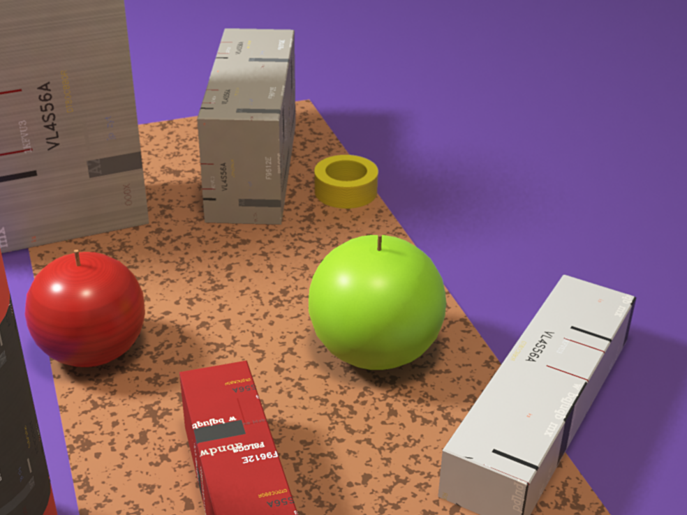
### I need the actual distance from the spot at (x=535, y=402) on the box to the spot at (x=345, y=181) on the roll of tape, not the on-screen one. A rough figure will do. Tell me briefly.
The distance is about 28 centimetres.

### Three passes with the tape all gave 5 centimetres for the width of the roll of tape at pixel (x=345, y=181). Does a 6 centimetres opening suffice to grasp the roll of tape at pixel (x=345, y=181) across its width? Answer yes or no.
yes

